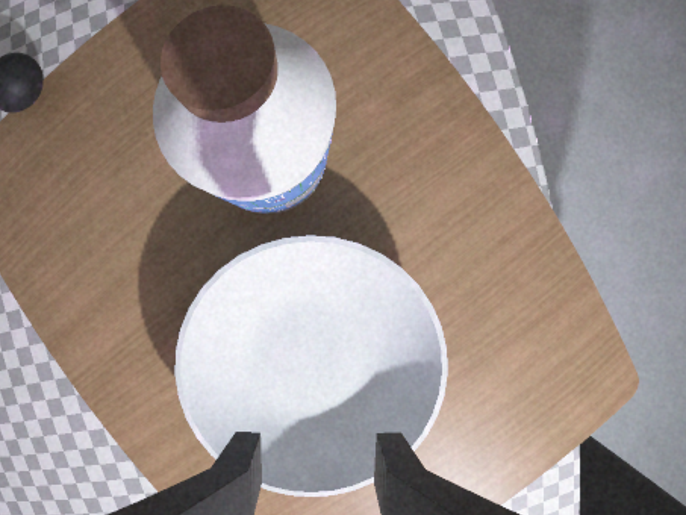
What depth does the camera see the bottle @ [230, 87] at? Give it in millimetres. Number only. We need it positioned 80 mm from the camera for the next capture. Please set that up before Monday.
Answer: 111
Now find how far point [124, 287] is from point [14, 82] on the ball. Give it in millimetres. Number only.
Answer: 144
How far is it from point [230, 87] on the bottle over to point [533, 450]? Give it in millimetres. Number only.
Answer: 291
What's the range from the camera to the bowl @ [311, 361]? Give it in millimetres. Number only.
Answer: 268
